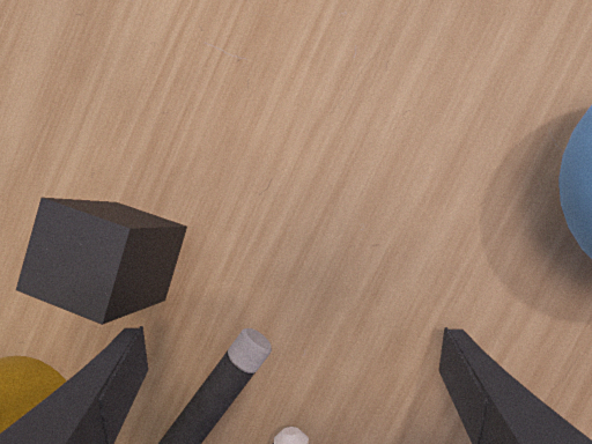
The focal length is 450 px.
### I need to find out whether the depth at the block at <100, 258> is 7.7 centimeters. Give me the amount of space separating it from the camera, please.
~13.5 centimeters

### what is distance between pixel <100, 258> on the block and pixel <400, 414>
~11.4 centimeters

